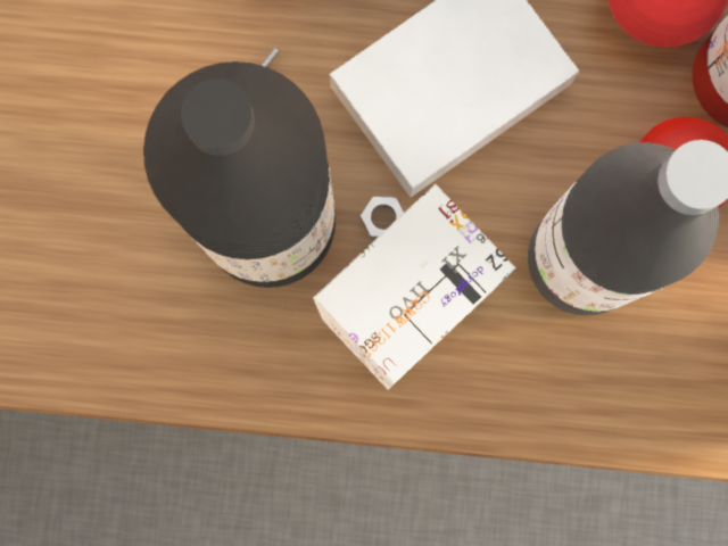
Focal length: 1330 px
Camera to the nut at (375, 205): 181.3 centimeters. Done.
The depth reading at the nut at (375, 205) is 181.3 centimeters.
